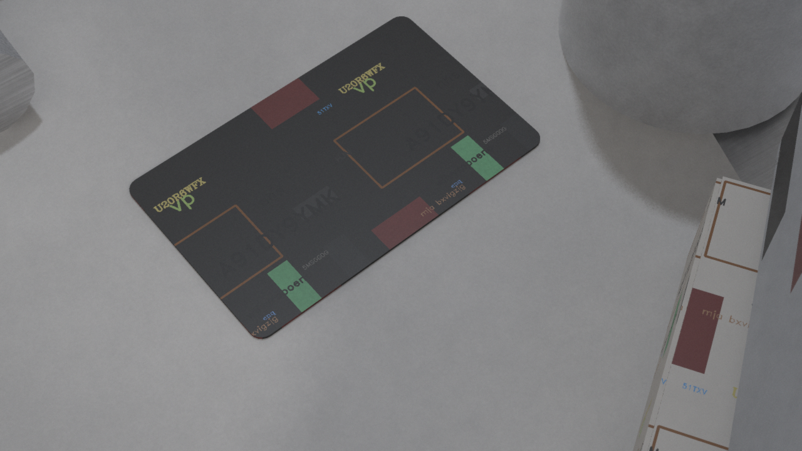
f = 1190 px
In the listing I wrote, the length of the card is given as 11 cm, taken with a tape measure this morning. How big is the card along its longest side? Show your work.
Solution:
Physical size = 11.0 cm, as given
There's nothing to calculate: the length is 11.0 cm.
